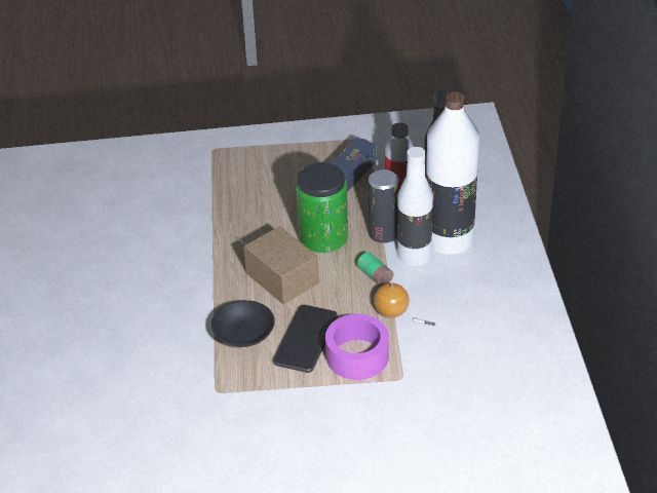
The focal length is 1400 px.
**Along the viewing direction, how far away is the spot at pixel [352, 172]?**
The spot at pixel [352, 172] has a depth from the camera of 2.61 m.

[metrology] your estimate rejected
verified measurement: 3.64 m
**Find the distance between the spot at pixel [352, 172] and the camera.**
The camera is separated from the spot at pixel [352, 172] by 3.64 m.

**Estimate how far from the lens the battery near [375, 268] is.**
The camera depth at the battery near [375, 268] is 3.38 m.

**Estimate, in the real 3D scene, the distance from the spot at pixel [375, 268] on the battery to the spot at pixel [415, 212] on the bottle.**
A straight line from the spot at pixel [375, 268] on the battery to the spot at pixel [415, 212] on the bottle would be 0.17 m long.

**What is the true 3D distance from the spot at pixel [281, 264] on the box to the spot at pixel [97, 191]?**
Measured in 3D, the distance from the spot at pixel [281, 264] on the box to the spot at pixel [97, 191] is 0.64 m.

